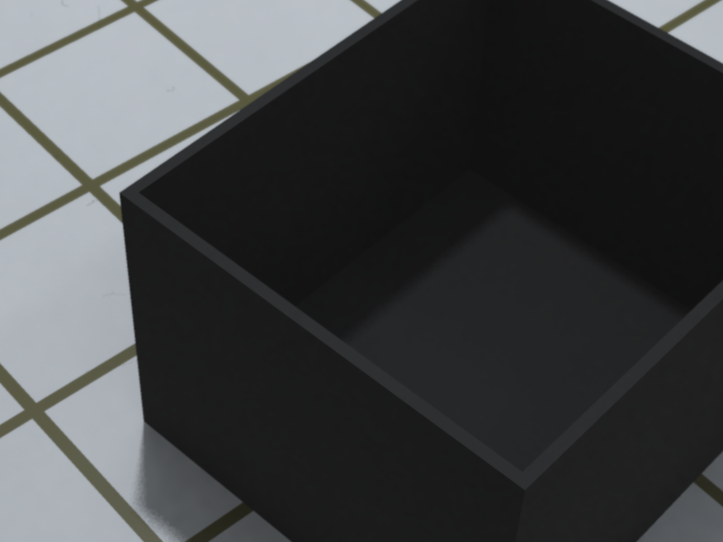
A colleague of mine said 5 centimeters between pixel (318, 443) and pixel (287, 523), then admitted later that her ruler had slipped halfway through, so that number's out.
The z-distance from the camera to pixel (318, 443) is 34 centimeters.
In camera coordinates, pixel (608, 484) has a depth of 33.5 centimeters.
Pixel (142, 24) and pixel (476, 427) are 17.7 centimeters apart.
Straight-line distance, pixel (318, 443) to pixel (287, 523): 4 centimeters.
